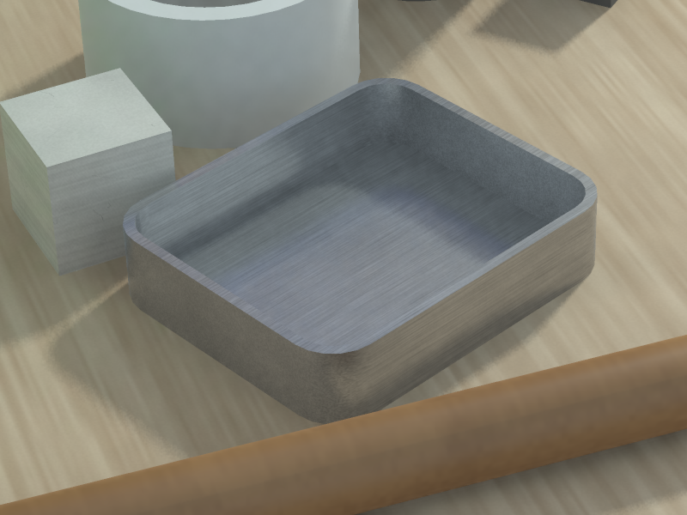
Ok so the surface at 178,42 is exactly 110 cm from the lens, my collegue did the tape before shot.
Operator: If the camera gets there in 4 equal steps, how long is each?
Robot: 27.5 cm
